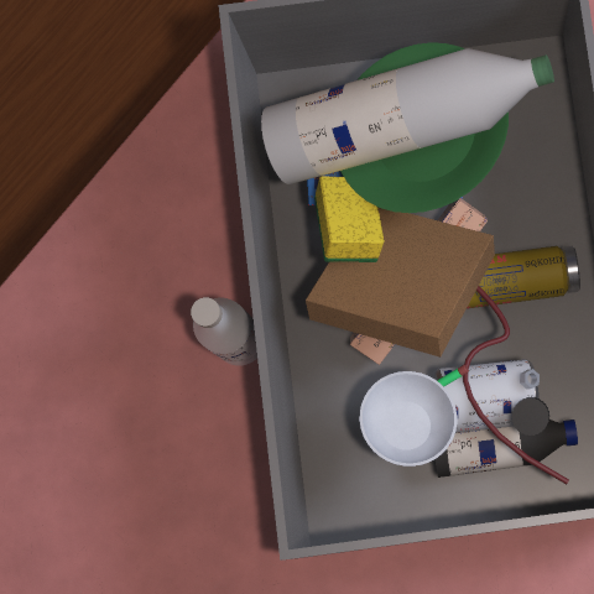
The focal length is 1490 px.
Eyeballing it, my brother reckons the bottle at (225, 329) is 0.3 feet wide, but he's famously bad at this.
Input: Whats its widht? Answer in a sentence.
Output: The physical width of the bottle at (225, 329) comes out to 0.2 feet.
